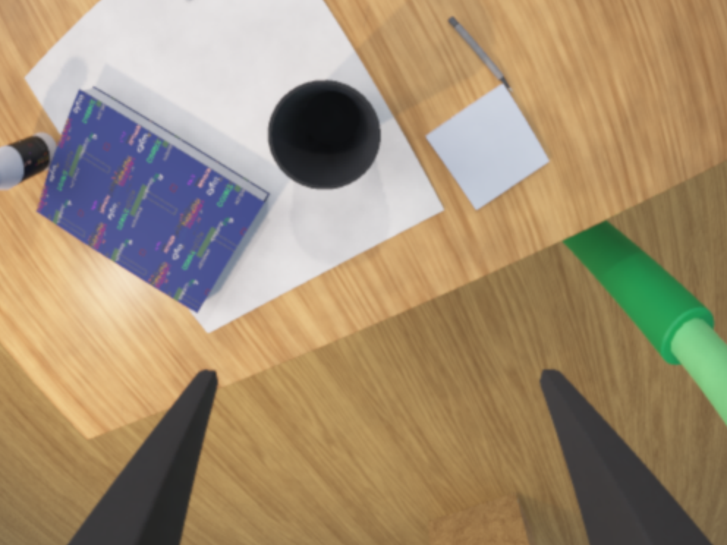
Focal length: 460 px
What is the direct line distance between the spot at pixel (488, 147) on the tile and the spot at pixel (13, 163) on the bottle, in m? 0.448 m
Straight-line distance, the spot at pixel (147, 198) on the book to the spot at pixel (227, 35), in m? 0.17 m
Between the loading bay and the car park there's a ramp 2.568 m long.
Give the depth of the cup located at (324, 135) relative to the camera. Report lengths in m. 0.407 m
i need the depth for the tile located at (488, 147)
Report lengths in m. 0.412 m
